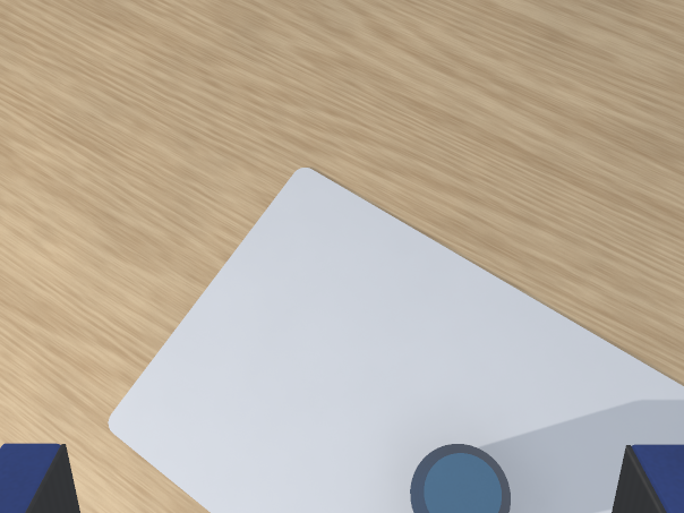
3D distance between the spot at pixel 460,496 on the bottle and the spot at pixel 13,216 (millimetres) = 355
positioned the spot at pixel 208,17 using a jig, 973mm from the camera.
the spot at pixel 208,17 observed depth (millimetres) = 973
